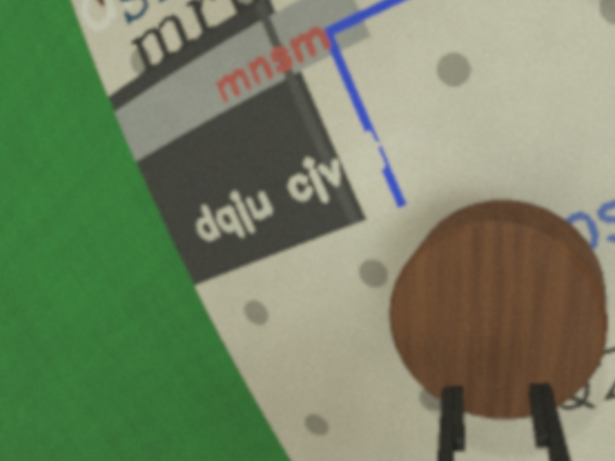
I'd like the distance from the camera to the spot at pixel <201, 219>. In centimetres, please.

about 18.9 cm

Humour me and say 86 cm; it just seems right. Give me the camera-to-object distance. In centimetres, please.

about 18.9 cm

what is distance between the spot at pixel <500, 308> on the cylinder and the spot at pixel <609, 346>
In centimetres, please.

about 4 cm

